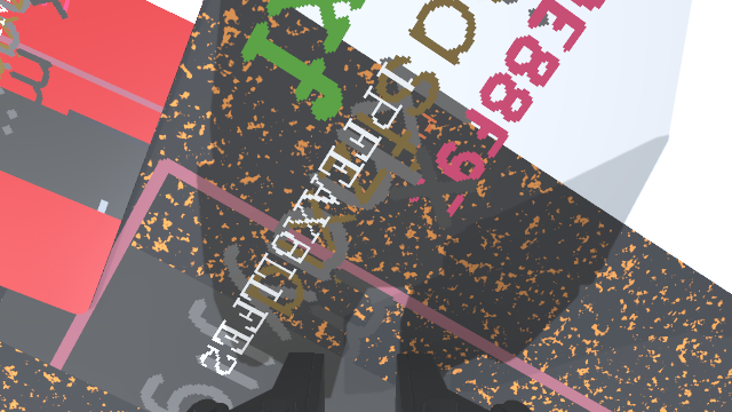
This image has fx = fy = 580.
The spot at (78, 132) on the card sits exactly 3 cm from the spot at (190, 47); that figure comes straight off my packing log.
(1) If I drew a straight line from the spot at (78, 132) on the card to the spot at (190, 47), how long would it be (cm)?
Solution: 3
